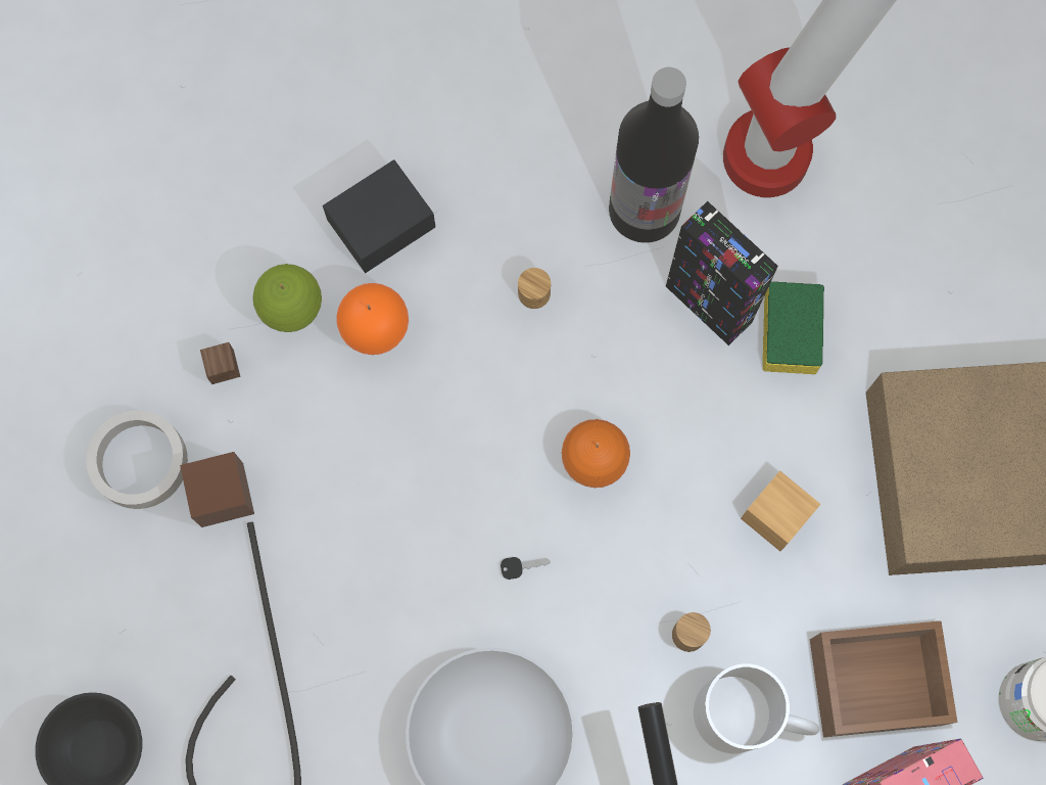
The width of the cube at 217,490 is 0.06 meters.
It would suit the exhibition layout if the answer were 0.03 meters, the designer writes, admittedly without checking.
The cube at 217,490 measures 0.06 meters across.
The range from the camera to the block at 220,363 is 1.61 meters.
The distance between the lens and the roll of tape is 1.61 meters.
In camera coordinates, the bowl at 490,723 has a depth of 1.55 meters.
